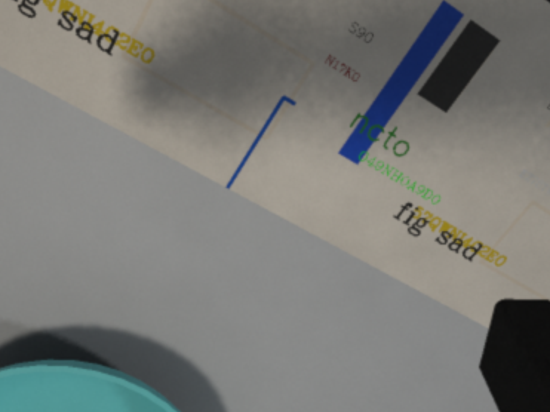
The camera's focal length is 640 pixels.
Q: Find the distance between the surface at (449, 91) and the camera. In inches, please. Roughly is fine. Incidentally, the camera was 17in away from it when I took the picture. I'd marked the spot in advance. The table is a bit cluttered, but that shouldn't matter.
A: 17
